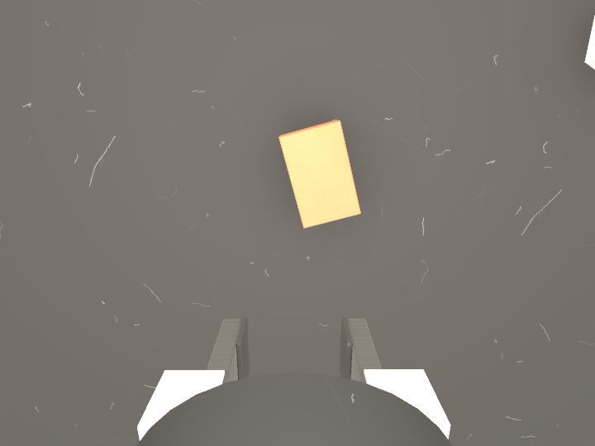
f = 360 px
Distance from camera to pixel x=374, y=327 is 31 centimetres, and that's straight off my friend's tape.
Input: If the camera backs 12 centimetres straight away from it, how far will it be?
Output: 43 centimetres
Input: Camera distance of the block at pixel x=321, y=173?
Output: ~24.5 centimetres
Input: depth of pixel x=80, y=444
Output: ~34.3 centimetres
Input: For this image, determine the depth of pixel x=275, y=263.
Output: ~29.2 centimetres
